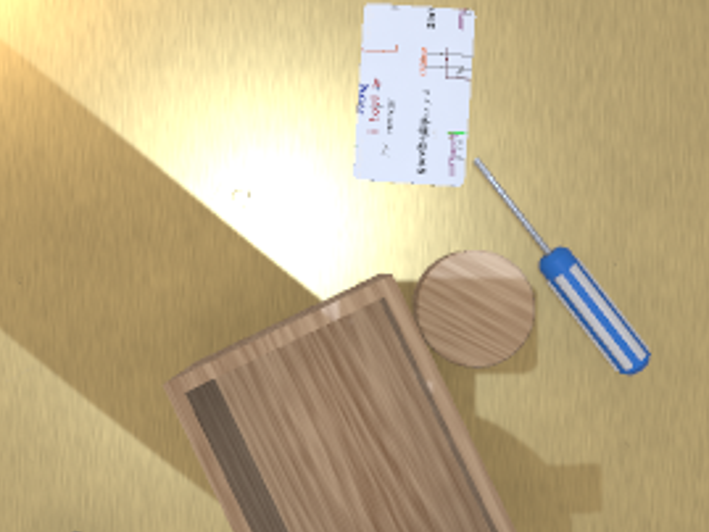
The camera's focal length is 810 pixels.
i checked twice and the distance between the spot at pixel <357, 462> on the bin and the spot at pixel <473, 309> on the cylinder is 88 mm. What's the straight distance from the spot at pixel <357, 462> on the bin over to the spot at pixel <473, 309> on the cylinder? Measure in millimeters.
88 mm
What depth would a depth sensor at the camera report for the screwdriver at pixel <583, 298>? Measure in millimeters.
The camera is 357 mm from the screwdriver at pixel <583, 298>.
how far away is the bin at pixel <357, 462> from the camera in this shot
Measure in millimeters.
367 mm from the camera.
